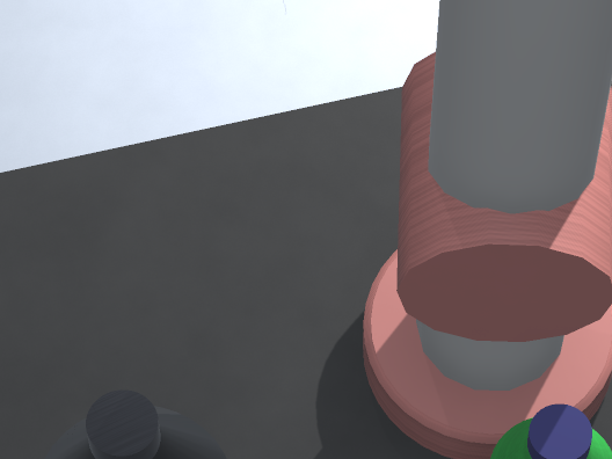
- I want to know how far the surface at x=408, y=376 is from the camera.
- approximately 144.9 cm
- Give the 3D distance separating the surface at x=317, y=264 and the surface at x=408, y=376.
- approximately 10.3 cm
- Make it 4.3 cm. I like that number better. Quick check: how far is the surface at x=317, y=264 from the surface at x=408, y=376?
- approximately 10.3 cm
